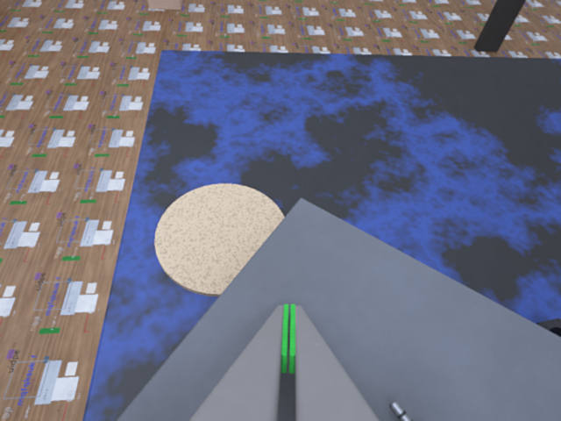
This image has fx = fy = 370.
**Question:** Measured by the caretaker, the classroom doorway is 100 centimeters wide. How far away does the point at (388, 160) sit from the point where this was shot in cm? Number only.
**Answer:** 32.4

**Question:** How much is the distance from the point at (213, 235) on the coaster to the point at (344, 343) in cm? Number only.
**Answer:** 13.7

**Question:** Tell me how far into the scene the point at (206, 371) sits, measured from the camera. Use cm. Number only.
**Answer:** 13.9

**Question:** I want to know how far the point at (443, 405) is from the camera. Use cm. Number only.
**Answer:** 13.7

